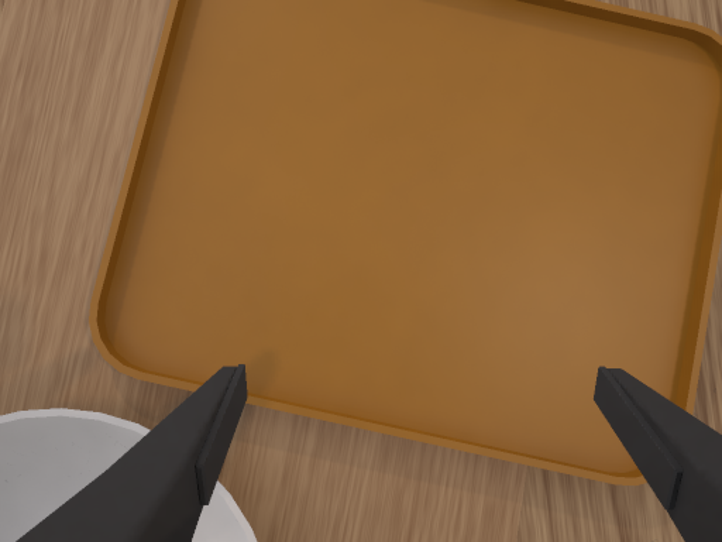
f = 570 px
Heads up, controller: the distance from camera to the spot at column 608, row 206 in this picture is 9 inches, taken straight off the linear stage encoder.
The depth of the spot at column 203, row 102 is 9 inches.
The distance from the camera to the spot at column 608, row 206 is 9 inches.
